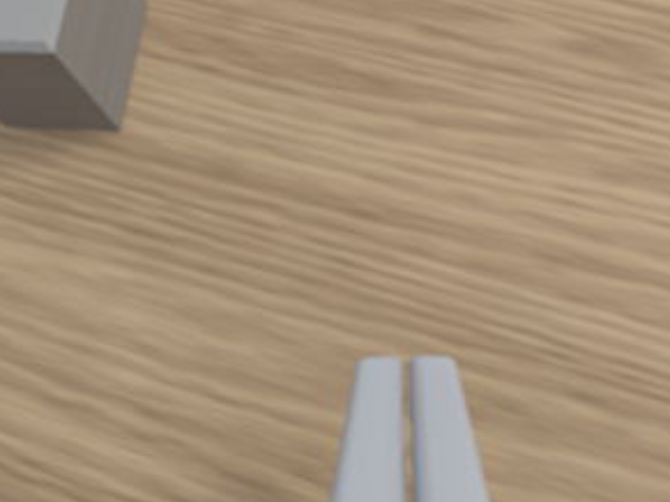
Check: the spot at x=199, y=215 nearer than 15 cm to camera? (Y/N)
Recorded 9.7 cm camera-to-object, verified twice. Y
